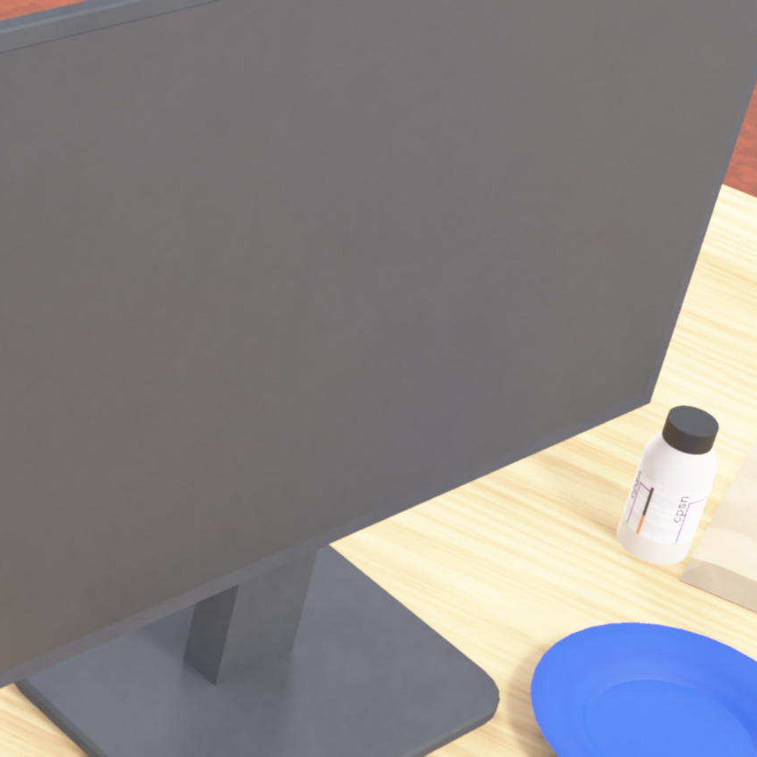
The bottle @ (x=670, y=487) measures 41 millimetres across.
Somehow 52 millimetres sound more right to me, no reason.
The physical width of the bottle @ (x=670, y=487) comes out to 41 millimetres.
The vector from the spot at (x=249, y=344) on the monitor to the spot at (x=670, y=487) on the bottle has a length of 396 millimetres.
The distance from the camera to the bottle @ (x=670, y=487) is 1483 millimetres.
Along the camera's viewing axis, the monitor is 1173 millimetres out.
